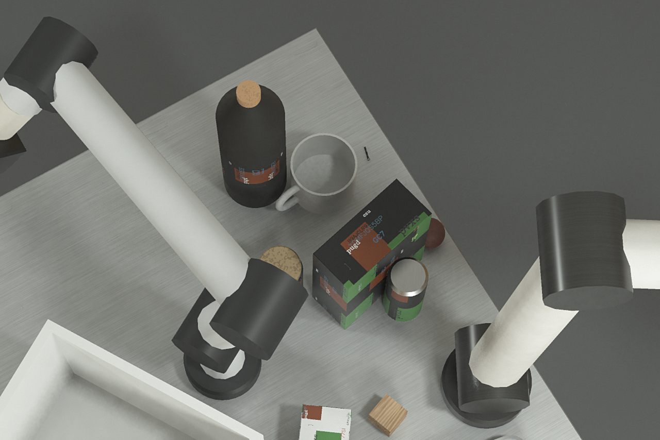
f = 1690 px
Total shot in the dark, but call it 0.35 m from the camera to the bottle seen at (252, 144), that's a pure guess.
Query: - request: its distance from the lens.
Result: 2.12 m.
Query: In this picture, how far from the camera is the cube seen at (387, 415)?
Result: 2.22 m.
